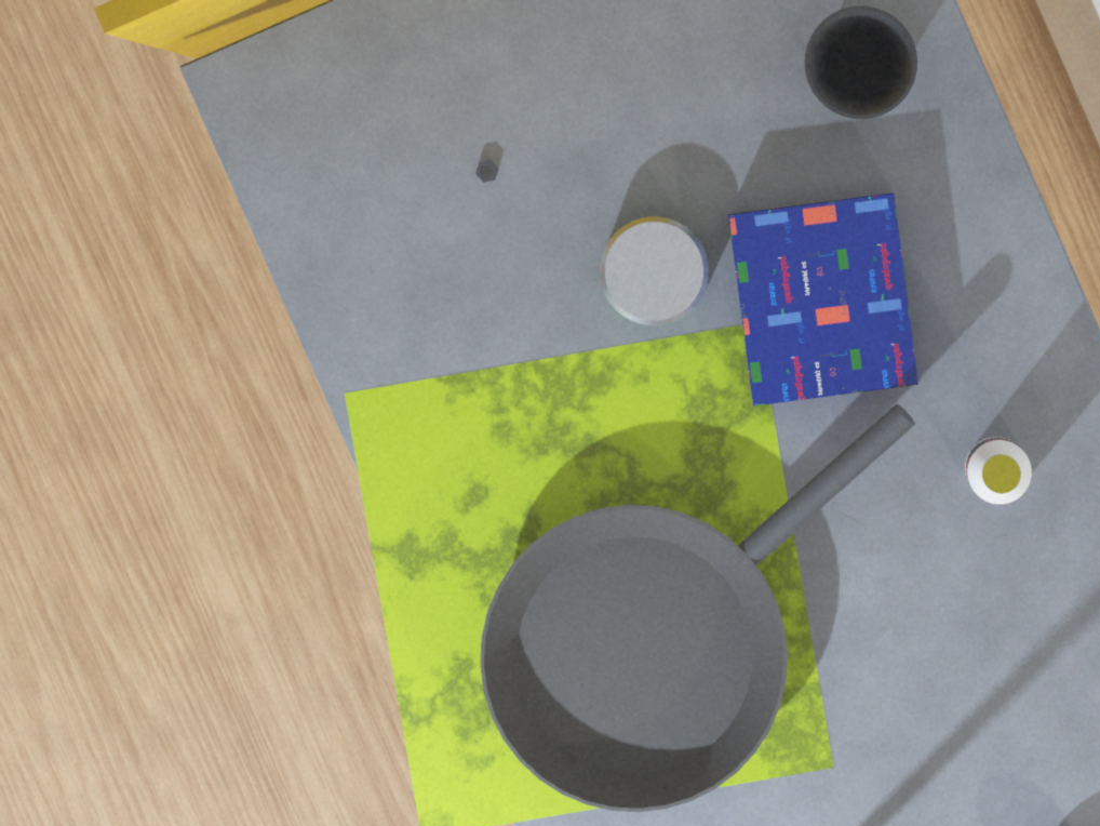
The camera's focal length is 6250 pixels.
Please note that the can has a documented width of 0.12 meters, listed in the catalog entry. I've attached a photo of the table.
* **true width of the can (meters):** 0.12
